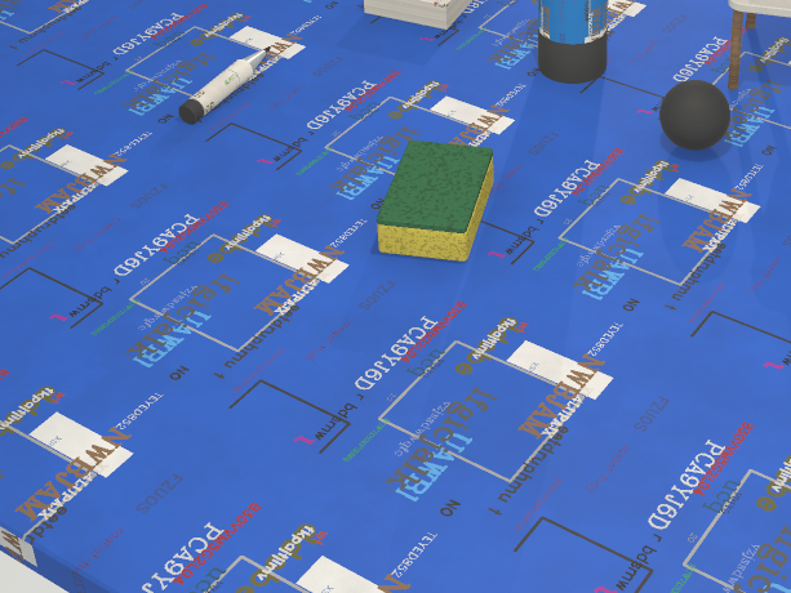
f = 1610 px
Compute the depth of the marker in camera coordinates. The camera is 1.37 m from the marker.
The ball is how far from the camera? 1.27 m from the camera.
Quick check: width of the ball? It measures about 0.05 m.
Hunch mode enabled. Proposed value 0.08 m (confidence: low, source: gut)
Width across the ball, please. 0.05 m
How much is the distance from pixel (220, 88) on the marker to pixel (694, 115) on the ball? They're about 0.4 m apart.
